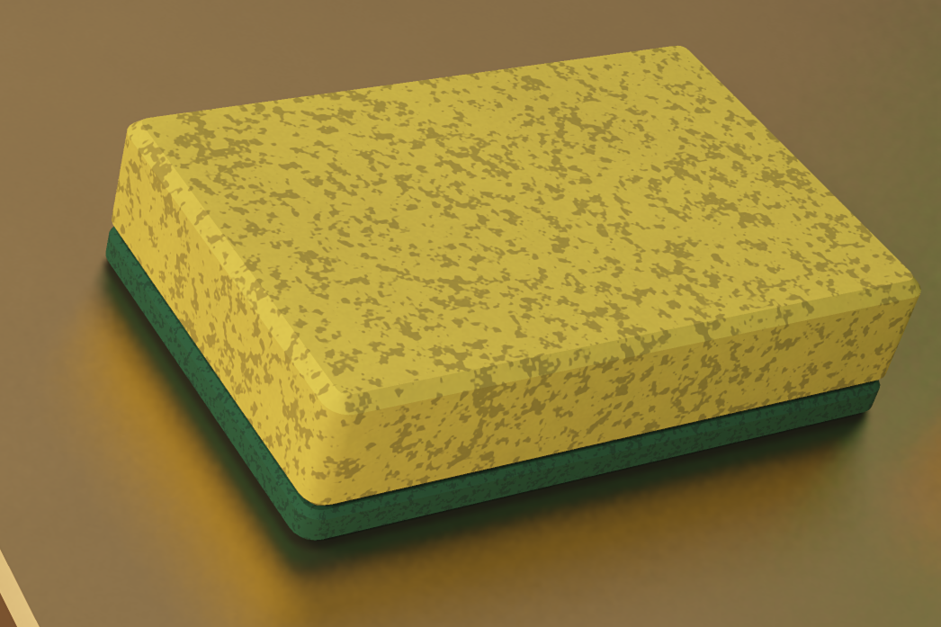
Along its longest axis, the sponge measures 11.2 centimeters.
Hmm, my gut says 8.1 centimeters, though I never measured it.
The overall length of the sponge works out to 11.2 centimeters.
